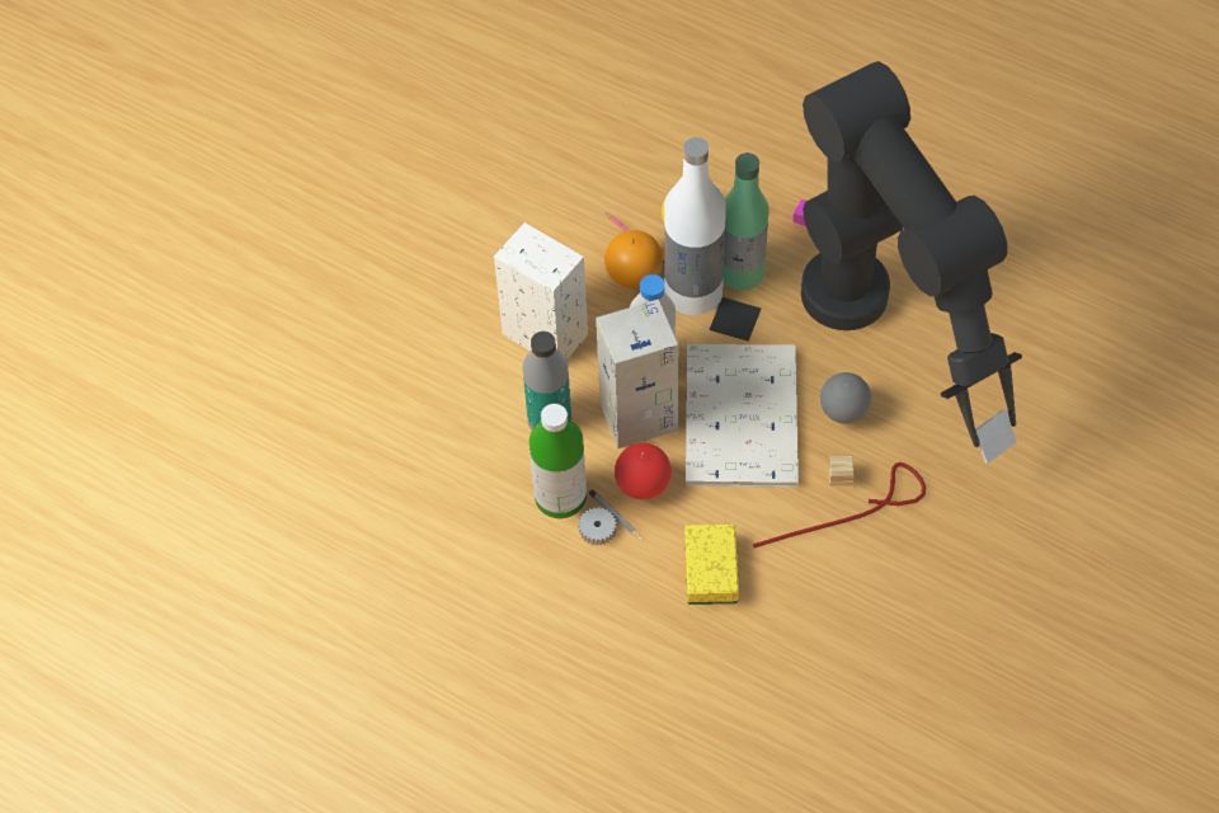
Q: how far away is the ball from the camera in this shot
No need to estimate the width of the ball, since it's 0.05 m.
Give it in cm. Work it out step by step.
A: True size = 5.0 cm (as stated)
Endpoints: (827, 379), (864, 416)
Apparent size = √((864 - 827)² + (416 - 379)²) = 52 px
Focal length ≈ 2240 px
Depth = focal length · true size / apparent size = 2240 · 5.0 / 52 = 215.4 cm
